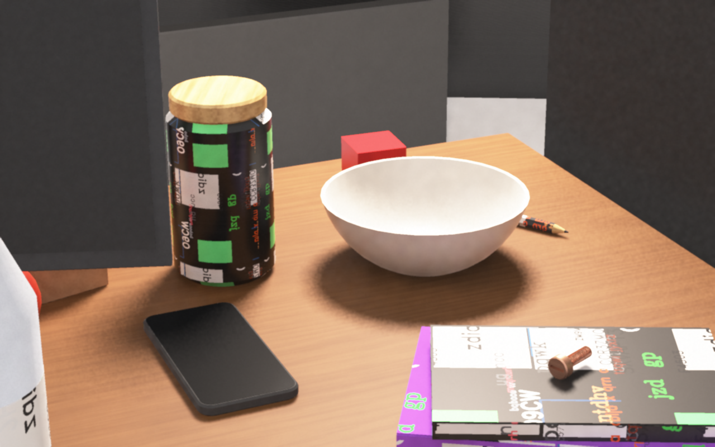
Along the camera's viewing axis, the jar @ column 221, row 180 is 1114 millimeters out.
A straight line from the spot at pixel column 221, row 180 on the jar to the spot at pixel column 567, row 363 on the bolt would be 305 millimeters long.
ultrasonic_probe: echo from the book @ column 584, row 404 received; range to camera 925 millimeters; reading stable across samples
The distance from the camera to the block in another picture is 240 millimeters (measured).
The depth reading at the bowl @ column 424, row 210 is 1245 millimeters.
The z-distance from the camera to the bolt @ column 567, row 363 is 947 millimeters.
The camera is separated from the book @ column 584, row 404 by 925 millimeters.
